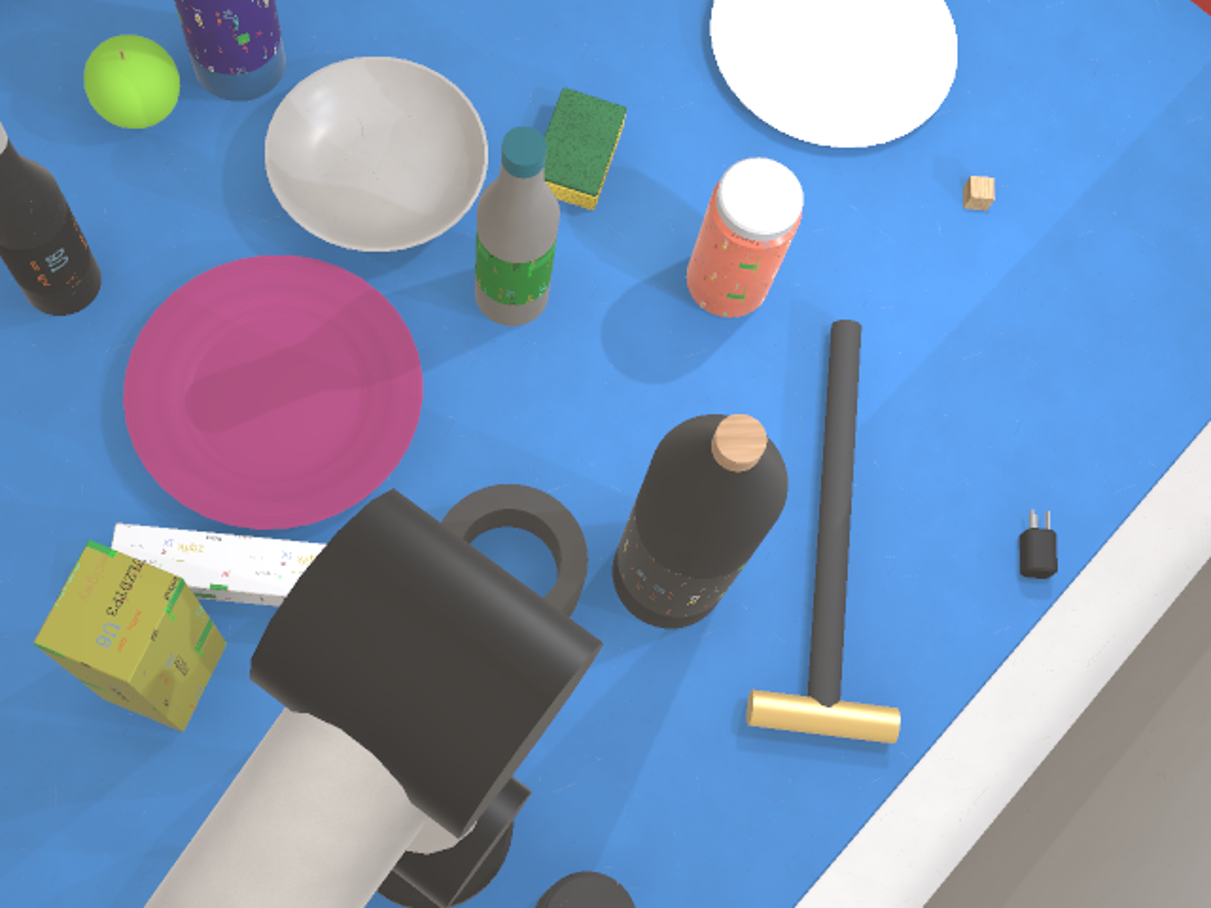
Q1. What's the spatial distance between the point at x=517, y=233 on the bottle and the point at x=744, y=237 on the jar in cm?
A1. Roughly 16.8 cm

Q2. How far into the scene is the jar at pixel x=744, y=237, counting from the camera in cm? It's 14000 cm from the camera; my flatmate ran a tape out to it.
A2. That 14000 cm doesn't fit this picture. I'd estimate 111.5 cm.

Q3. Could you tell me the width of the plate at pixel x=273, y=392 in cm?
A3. Roughly 22.5 cm

